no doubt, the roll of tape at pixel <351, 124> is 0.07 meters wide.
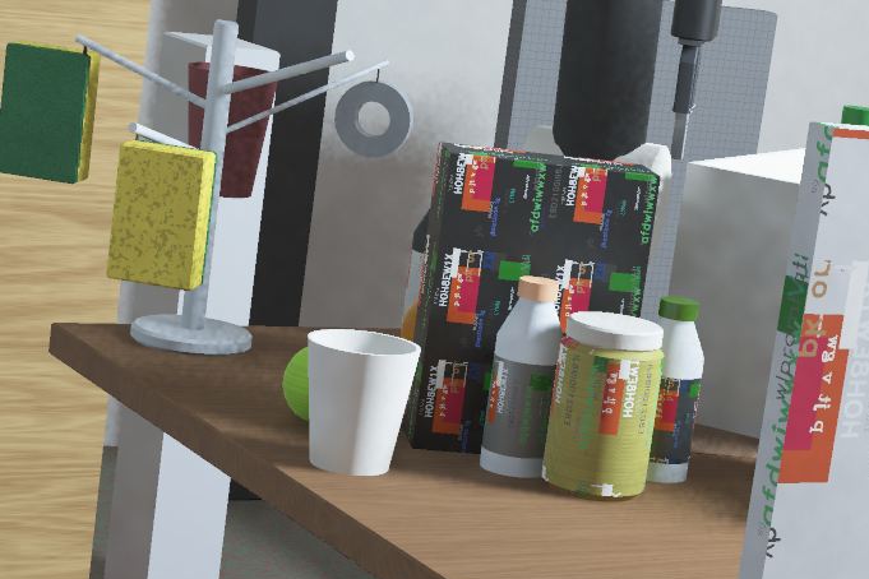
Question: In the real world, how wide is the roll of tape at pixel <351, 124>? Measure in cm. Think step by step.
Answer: Real span: about 7.0 cm (your figure)
No estimate is needed, so the answer is 7.0 cm.
